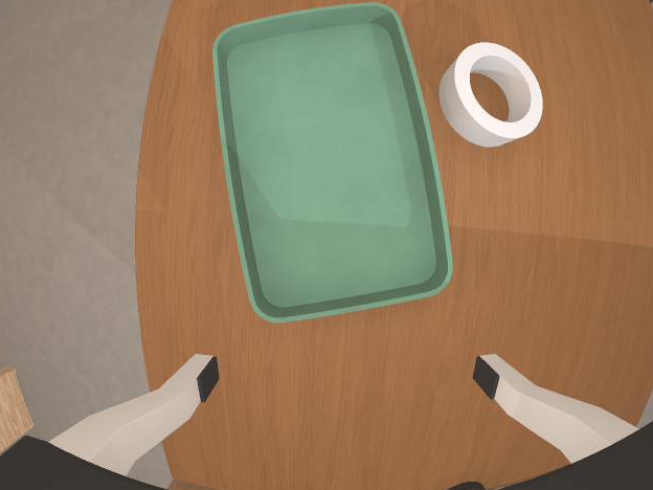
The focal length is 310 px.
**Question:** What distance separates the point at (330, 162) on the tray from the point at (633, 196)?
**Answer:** 46.8 cm

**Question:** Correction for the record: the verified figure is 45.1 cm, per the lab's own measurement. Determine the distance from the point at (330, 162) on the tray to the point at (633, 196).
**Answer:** 45.1 cm

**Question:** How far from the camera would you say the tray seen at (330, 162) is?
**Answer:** 29.7 cm

